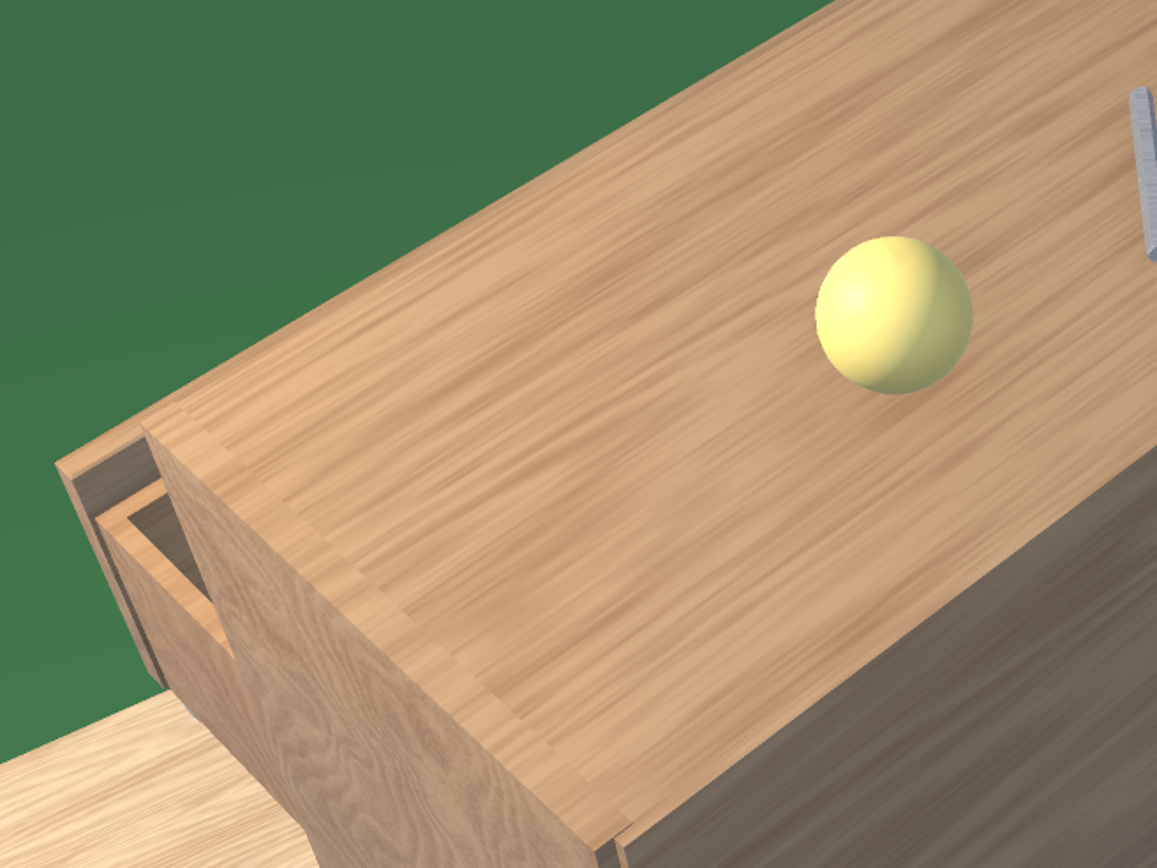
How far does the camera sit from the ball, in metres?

0.593

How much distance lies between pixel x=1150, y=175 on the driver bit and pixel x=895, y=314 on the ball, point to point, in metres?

0.111

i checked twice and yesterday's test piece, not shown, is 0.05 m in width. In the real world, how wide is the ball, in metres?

0.039

